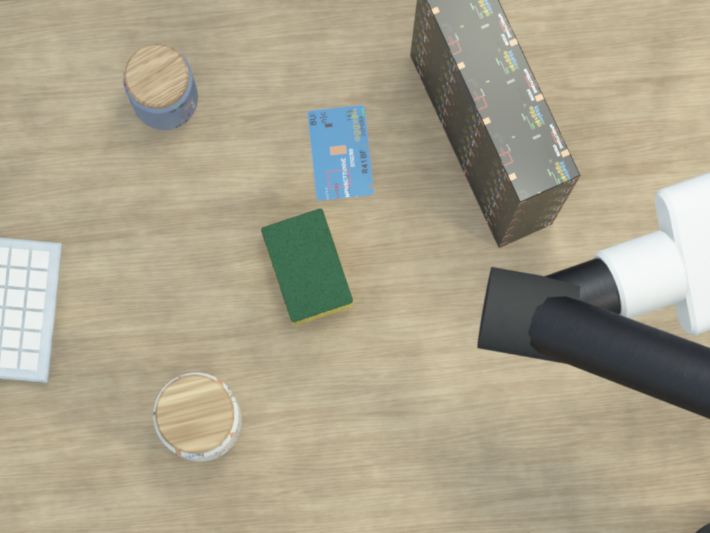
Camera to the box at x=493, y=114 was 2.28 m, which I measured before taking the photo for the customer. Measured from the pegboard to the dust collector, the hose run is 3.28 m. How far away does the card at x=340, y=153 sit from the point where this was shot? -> 2.6 m
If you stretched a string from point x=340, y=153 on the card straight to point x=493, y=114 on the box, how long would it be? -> 0.35 m
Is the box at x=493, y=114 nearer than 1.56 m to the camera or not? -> no
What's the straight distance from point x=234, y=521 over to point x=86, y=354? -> 0.23 m
